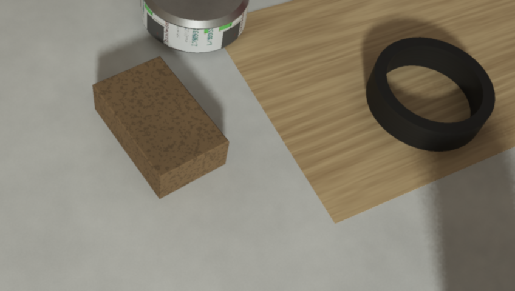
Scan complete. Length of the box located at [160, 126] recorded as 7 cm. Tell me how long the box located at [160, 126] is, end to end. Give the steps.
Physical size ≈ 7.0 cm (given)
Answer: 7.0 cm
